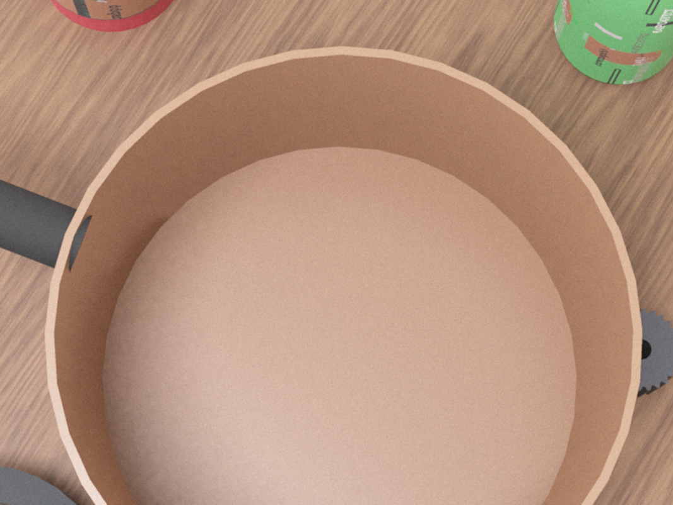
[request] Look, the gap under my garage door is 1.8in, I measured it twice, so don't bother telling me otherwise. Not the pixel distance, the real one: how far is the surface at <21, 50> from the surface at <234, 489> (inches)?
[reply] 7.9in
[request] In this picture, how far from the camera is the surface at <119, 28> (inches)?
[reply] 28.6in
